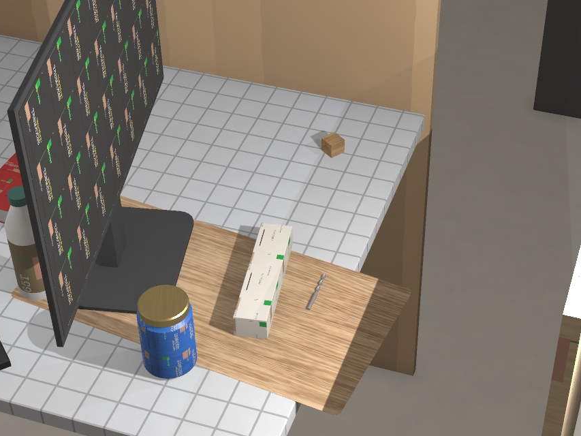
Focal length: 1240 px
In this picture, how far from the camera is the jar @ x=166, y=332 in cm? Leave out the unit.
160
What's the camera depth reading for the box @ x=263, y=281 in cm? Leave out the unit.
175
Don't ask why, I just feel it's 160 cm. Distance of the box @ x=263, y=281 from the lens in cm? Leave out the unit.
175
